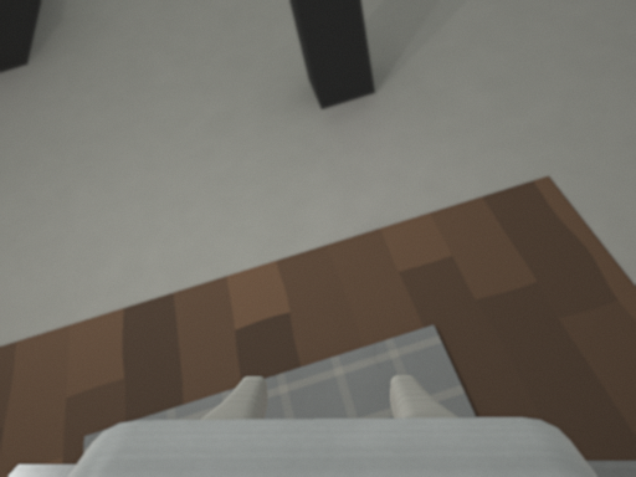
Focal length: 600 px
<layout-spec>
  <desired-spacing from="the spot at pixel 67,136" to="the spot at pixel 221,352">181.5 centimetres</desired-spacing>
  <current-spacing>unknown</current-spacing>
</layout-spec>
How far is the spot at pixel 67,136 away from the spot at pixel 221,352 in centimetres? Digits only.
162.4

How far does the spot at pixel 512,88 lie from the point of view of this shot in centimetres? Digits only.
154.4

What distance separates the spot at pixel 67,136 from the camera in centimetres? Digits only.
181.5

